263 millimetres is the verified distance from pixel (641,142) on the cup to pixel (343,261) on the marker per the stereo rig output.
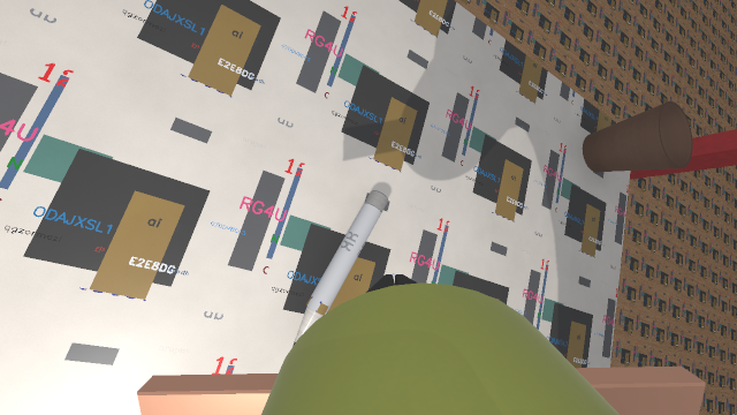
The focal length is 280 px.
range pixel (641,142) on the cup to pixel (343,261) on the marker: 263 millimetres
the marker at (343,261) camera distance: 163 millimetres
